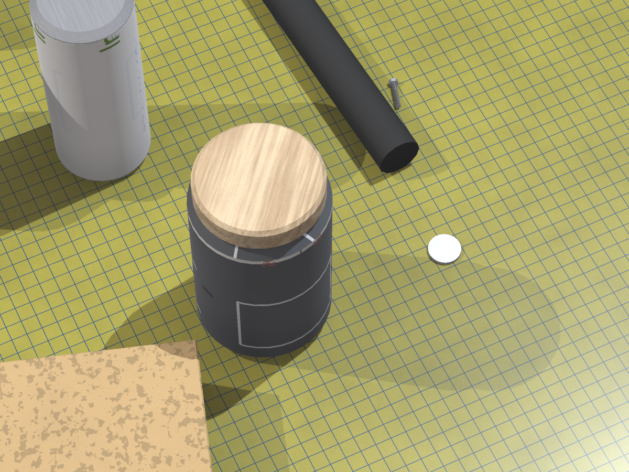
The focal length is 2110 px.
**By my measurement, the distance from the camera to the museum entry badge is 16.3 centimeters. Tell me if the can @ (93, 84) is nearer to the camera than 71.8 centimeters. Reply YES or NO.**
NO

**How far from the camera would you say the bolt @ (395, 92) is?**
119.2 centimeters

